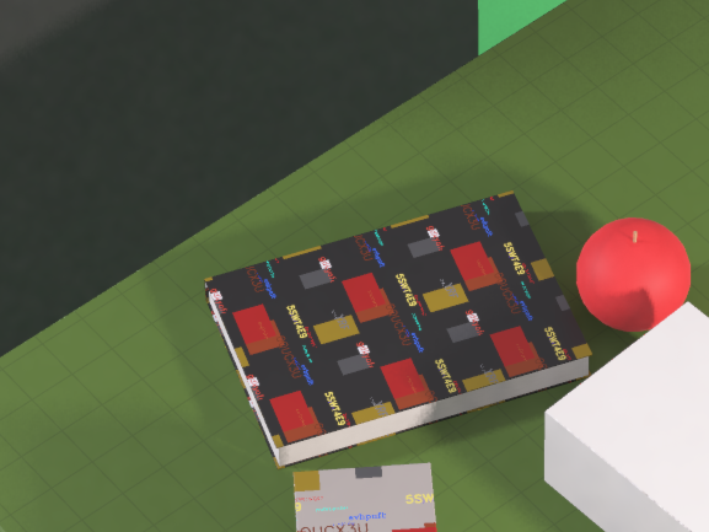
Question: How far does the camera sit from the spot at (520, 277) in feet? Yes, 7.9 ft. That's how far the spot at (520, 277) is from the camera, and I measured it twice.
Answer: I'll go with the given 7.9 ft.

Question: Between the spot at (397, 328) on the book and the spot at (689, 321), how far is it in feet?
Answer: Straight line: 0.5 ft.

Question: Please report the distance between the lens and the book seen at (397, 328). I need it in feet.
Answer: 7.8 ft.

